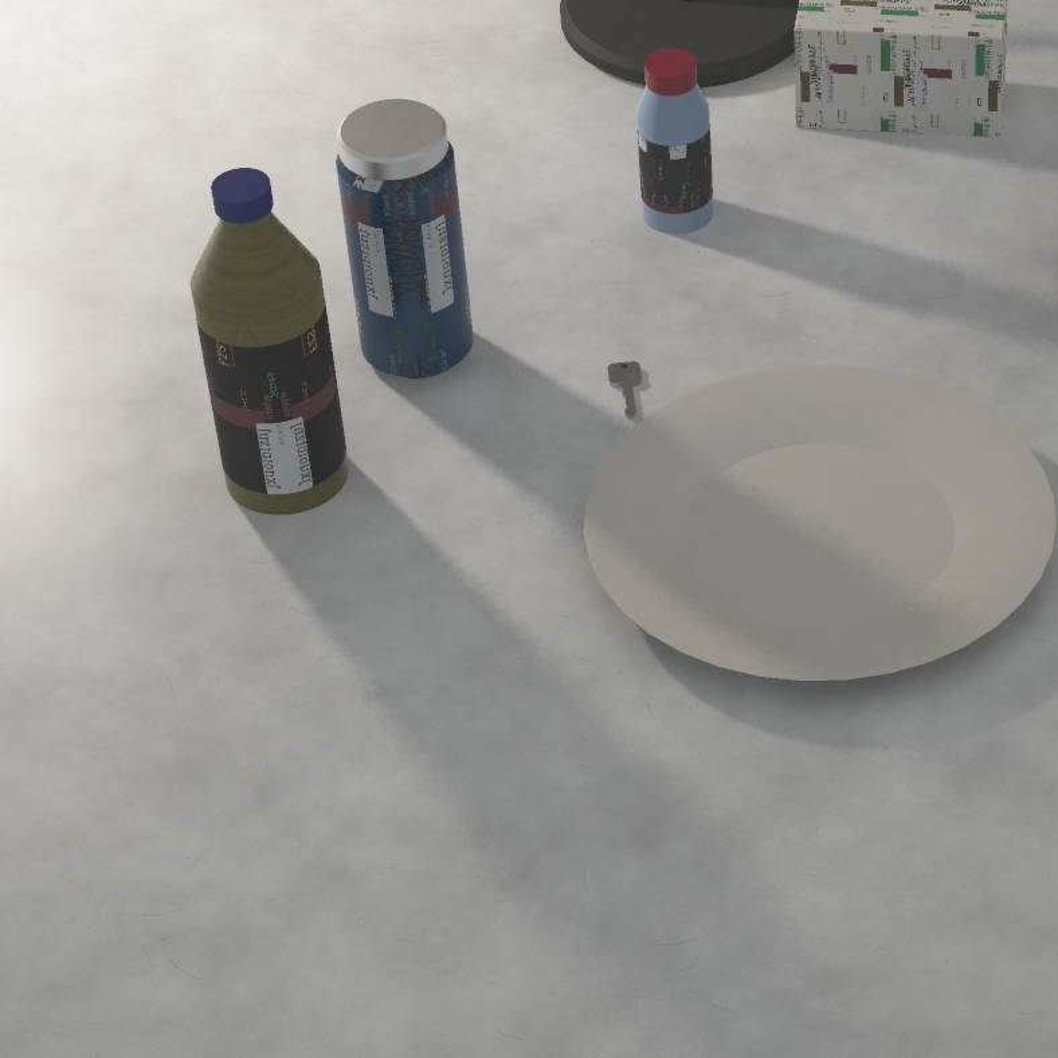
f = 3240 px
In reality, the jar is 0.06 m wide.
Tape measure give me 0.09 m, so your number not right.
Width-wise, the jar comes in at 0.09 m.
